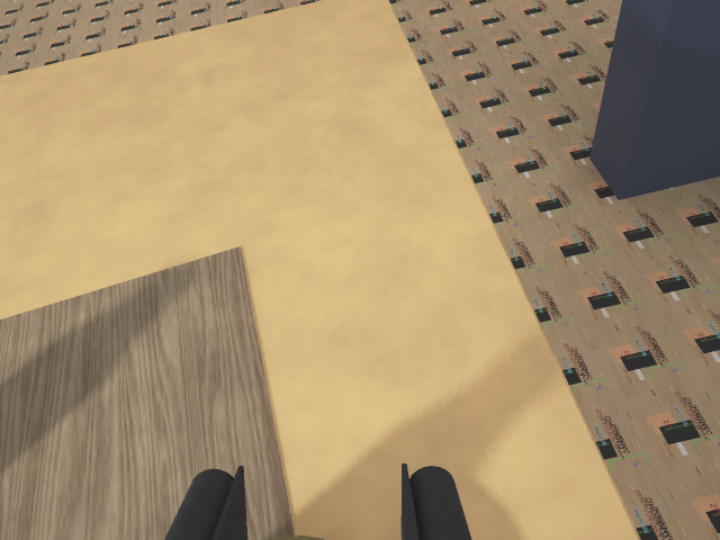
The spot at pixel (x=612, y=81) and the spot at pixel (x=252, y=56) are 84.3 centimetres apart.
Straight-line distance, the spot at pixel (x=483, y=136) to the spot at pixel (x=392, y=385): 118.9 centimetres.
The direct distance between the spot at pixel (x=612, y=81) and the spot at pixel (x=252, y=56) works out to 84.3 centimetres.
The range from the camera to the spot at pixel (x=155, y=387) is 30 centimetres.
